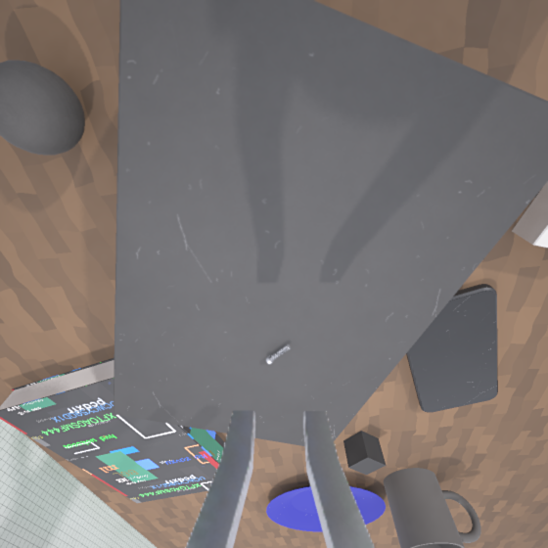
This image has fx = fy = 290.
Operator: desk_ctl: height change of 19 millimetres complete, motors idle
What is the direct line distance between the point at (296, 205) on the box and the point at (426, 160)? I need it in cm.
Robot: 5.5
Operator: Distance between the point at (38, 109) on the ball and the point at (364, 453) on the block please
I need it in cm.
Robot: 41.1
